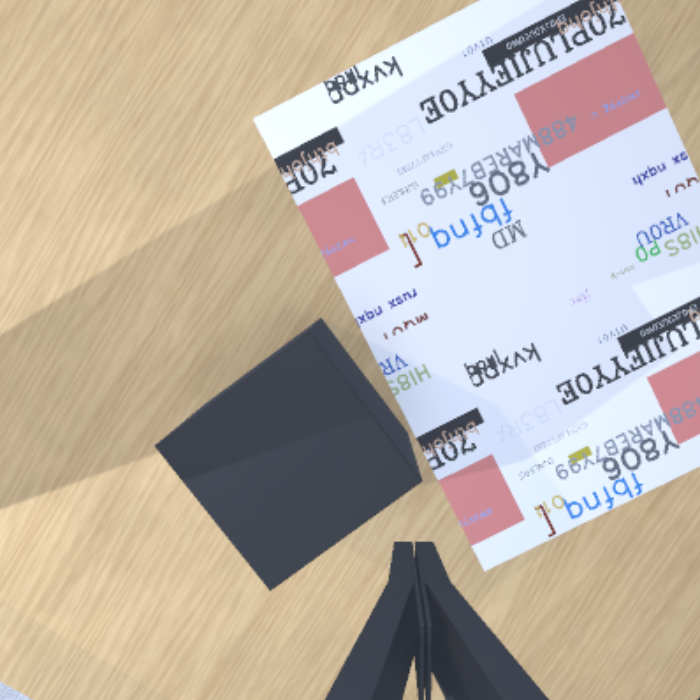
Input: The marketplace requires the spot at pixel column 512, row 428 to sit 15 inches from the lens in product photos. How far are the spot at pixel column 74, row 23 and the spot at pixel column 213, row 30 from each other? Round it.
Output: Roughly 3 inches.
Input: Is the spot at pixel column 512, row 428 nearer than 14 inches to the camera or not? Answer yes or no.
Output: Yes.
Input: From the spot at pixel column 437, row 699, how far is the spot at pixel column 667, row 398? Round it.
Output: About 9 inches.
